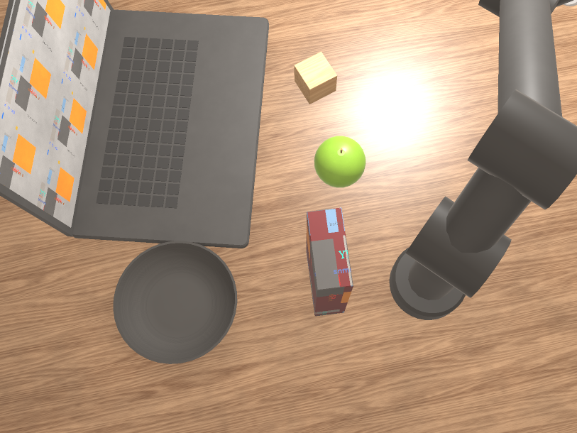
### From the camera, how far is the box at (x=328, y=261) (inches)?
Approx. 27.4 inches.

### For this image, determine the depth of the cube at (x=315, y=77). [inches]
Approx. 35.8 inches.

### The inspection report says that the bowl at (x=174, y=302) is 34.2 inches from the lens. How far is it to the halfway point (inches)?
17.1 inches.

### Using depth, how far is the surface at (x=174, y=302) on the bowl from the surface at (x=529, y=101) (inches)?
Approx. 20.5 inches.

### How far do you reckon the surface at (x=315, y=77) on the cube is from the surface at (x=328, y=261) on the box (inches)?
Approx. 12.9 inches.

